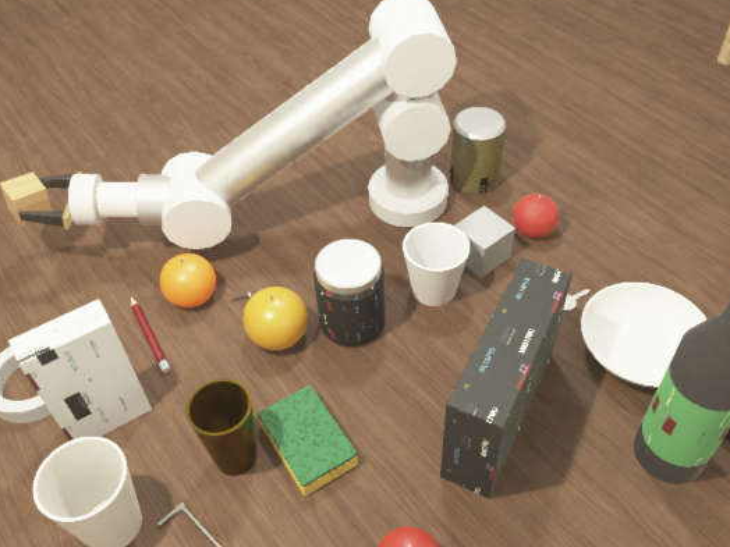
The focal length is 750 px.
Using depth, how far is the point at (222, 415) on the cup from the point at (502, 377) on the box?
31 centimetres
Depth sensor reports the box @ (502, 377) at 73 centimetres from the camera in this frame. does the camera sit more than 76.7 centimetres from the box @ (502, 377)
no
